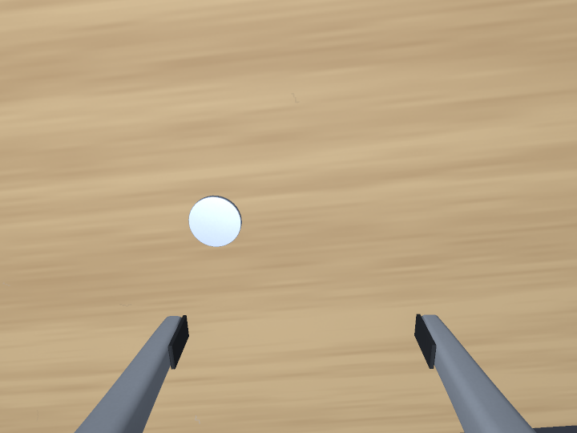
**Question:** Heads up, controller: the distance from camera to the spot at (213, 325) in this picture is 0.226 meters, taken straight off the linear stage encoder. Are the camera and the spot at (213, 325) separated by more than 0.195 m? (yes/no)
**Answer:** Yes.

